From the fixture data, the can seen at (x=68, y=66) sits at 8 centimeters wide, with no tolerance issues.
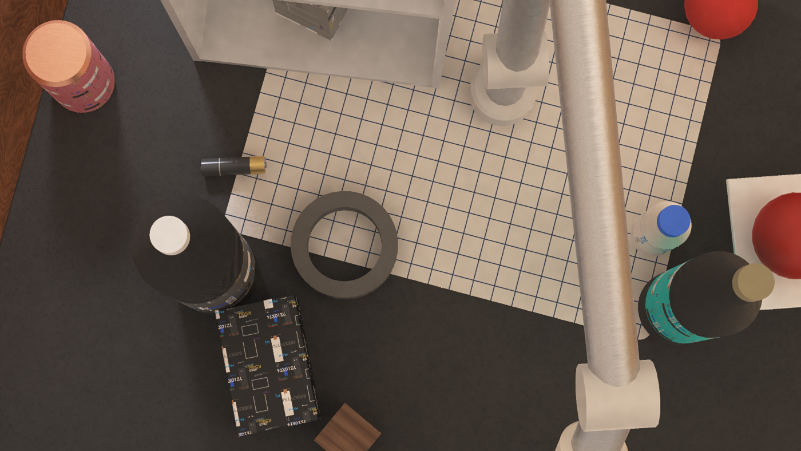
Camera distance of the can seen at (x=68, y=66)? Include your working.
Actual span ≈ 8.0 cm, as given
Edge pixels: (45, 90), (92, 43)
Apparent span = √((92 - 45)² + (90 - 43)²) = 66 px
Focal length ≈ 1330 px
Distance = focal length · actual span / apparent span = 1330 · 8.0 / 66 = 161.2 cm
